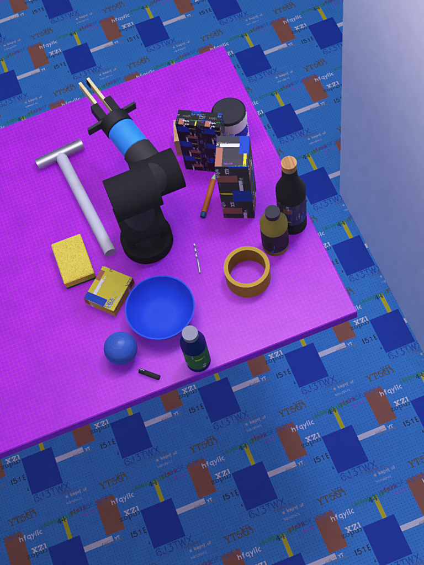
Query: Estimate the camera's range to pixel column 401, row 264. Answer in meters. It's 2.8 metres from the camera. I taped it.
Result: 2.8 metres
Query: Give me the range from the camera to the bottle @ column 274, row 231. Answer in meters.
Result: around 2 metres
